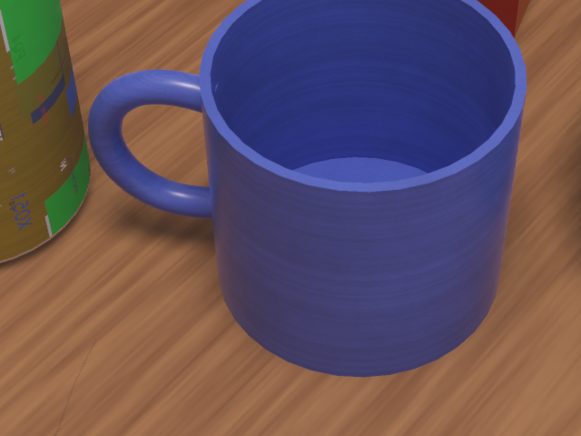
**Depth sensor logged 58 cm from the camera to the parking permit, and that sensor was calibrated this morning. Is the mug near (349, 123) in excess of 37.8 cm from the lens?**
yes

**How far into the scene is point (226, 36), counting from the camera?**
38.8 cm

